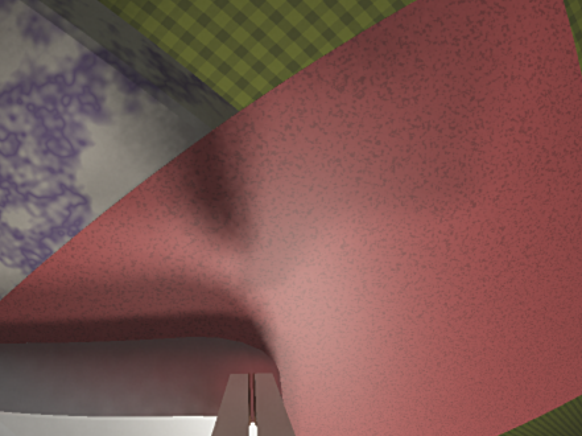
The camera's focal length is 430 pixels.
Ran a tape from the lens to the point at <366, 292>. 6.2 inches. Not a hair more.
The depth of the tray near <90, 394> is 5.6 inches.
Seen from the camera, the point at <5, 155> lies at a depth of 4.1 inches.
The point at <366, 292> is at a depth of 6.2 inches.
